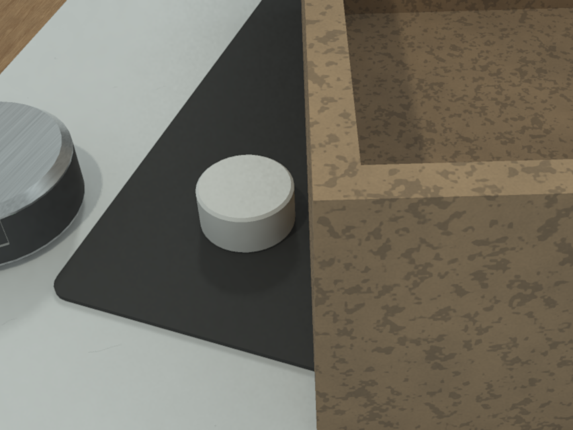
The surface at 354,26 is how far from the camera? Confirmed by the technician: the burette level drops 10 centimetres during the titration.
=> 48.3 centimetres.
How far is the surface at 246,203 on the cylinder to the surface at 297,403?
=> 9.2 centimetres.
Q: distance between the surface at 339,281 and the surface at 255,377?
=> 9.9 centimetres.
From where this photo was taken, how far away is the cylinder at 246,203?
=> 35 centimetres.
